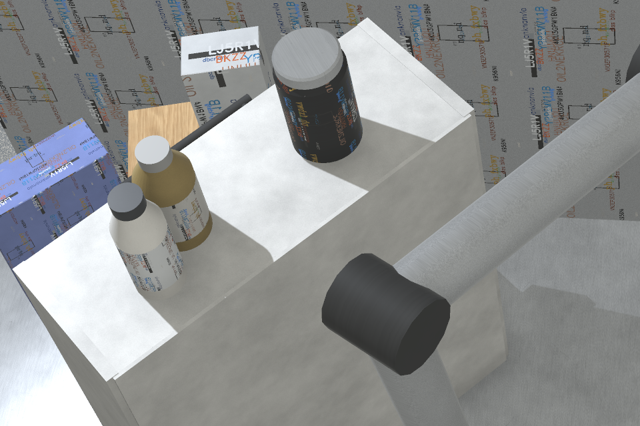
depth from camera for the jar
1.45 m
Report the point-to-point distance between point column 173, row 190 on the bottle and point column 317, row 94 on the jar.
0.15 m
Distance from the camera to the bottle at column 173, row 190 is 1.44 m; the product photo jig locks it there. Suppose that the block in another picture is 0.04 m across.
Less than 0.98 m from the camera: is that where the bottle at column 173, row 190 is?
no
